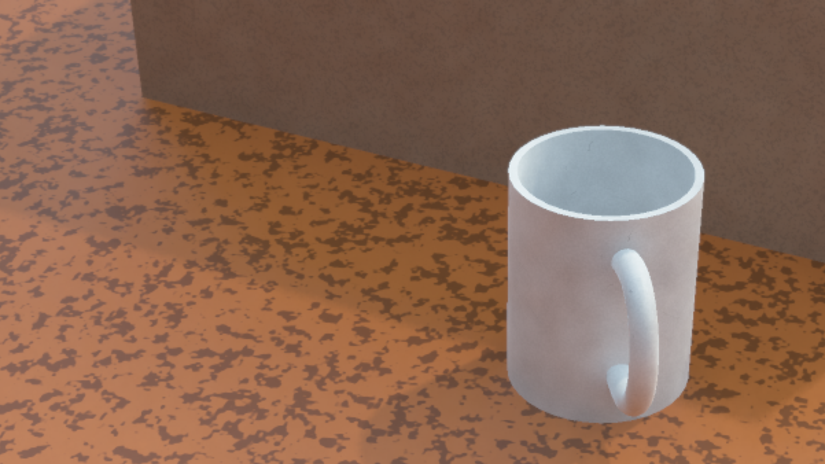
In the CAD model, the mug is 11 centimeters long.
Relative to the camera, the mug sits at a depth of 60 centimeters.
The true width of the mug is 7 centimeters.
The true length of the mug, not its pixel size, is 11 centimeters.
